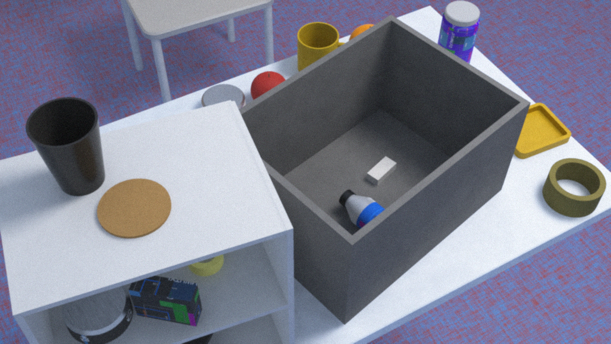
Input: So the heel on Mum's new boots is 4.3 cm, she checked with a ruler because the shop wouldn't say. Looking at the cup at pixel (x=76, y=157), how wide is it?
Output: about 7.2 cm
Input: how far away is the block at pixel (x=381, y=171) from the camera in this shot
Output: about 132.4 cm
